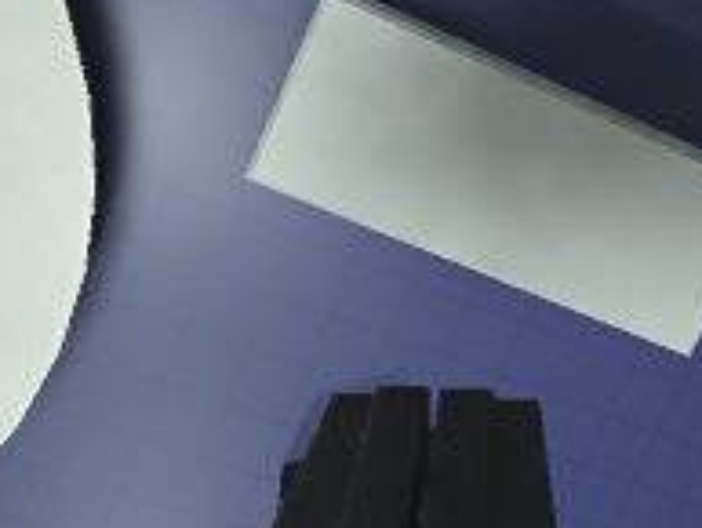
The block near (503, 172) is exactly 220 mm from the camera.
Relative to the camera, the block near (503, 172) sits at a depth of 220 mm.
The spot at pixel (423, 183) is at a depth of 221 mm.
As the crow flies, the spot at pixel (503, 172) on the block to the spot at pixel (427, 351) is 60 mm.
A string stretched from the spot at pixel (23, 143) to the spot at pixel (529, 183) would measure 108 mm.
